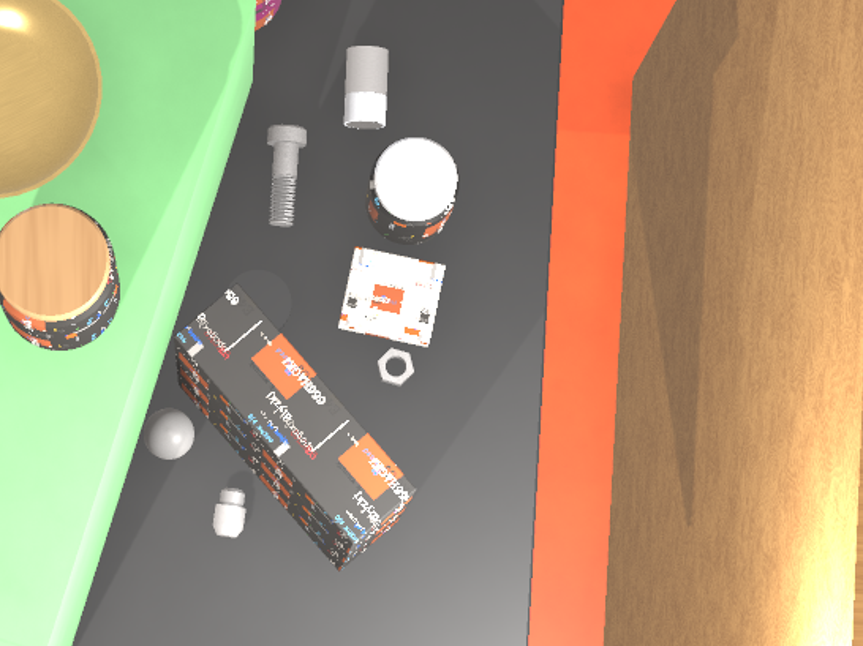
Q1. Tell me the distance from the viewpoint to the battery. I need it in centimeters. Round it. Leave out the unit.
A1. 281

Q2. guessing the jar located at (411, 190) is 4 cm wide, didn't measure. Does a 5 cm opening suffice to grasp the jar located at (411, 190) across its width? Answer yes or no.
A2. No

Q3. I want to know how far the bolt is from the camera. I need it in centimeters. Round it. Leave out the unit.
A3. 280

